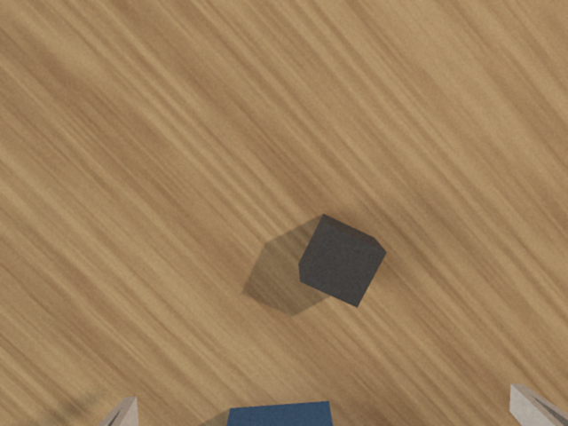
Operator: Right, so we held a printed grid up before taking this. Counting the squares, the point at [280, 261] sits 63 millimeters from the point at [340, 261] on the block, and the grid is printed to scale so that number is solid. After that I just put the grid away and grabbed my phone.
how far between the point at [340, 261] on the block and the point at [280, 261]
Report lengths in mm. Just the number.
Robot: 63
